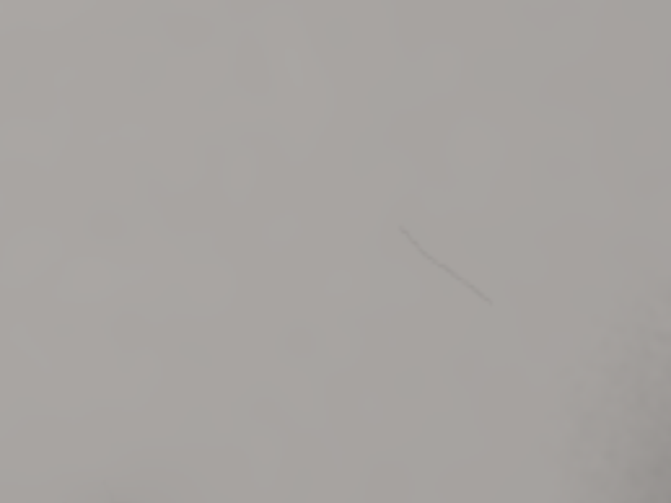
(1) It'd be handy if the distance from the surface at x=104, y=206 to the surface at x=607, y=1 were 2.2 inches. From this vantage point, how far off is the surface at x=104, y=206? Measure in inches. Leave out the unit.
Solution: 6.3
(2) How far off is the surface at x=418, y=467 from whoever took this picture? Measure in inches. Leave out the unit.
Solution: 5.8
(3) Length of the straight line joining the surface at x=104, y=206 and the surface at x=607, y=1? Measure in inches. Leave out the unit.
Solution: 2.4
